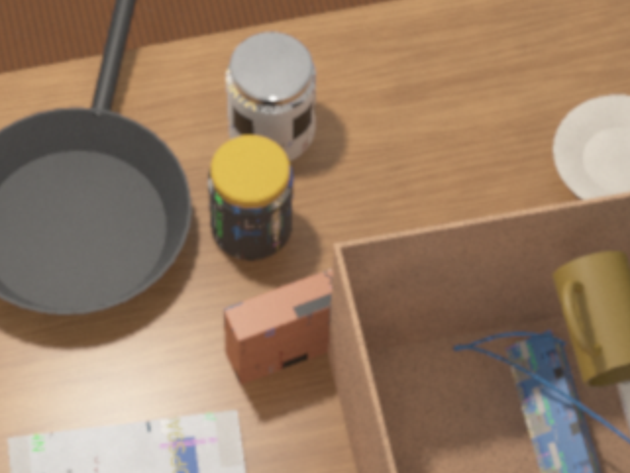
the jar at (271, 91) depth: 2.1 metres
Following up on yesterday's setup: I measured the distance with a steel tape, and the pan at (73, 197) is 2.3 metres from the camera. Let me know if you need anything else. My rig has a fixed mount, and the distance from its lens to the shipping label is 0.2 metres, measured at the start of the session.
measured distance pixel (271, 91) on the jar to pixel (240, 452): 0.4 metres
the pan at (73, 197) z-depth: 2.3 metres
